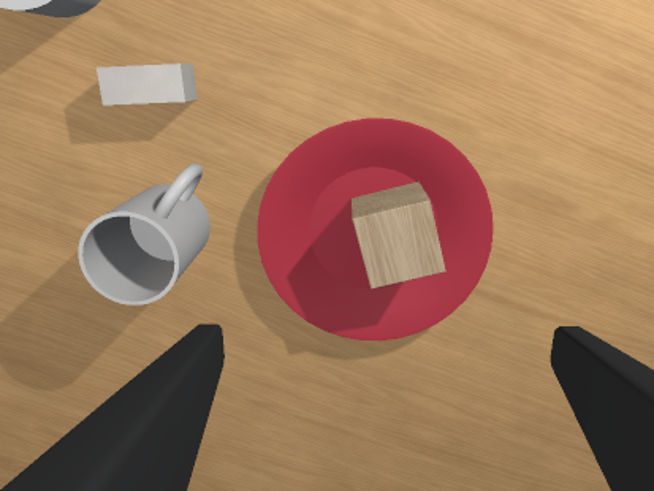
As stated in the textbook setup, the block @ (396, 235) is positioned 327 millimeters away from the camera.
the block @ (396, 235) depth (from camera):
327 millimeters
